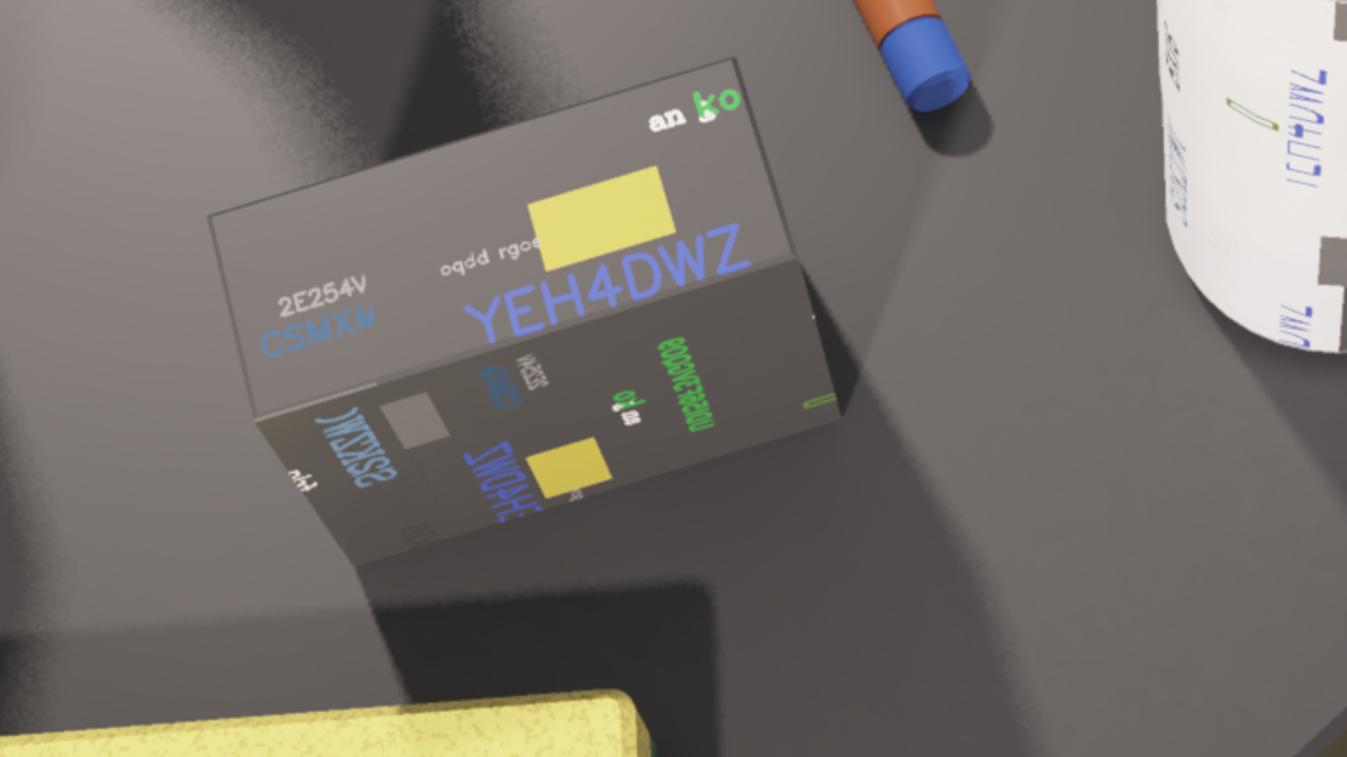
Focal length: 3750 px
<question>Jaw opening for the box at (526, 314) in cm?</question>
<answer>8</answer>
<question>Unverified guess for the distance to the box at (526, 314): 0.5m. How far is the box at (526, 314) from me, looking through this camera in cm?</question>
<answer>53.3</answer>
